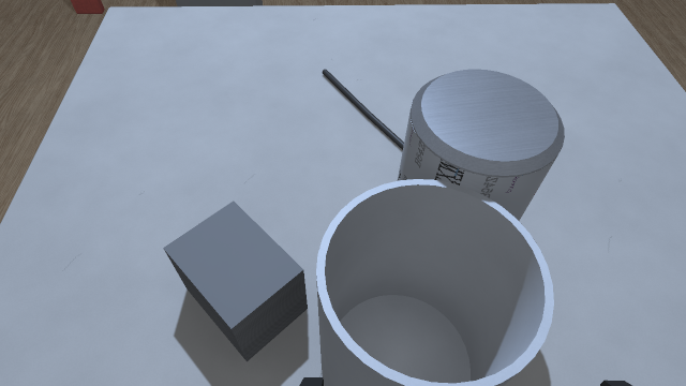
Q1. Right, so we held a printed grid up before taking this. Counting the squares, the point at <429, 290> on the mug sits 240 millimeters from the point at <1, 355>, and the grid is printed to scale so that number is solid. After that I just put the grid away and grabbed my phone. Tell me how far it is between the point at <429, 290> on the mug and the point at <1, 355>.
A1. 240 millimeters

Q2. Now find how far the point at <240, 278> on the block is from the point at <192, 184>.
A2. ~124 millimeters

